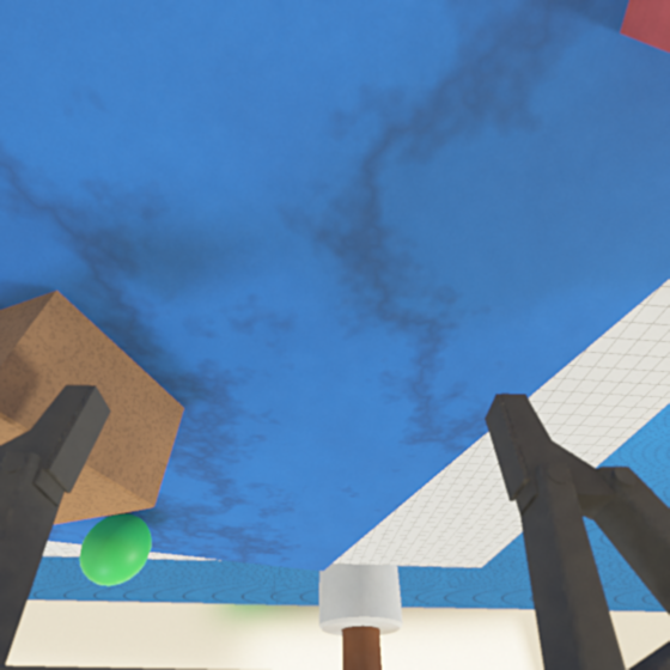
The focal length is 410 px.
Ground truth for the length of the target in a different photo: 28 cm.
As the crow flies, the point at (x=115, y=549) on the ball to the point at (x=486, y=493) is 22.4 cm.
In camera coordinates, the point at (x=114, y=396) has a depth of 14.9 cm.
